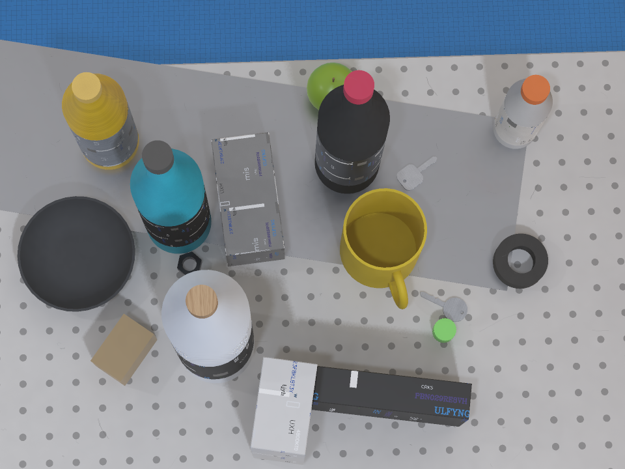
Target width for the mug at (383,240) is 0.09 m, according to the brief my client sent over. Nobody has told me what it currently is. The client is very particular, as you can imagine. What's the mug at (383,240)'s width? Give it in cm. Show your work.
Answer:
Distance from the camera ≈ 176.2 cm
Opposite edges: (341, 233), (418, 255)
Span in the image = √((418 − 341)² + (255 − 233)²) = 80 px
Focal length ≈ 1520 px
Real span = distance from the camera × span in the image / focal length = 176.2 × 80 / 1520 = 9.3 cm
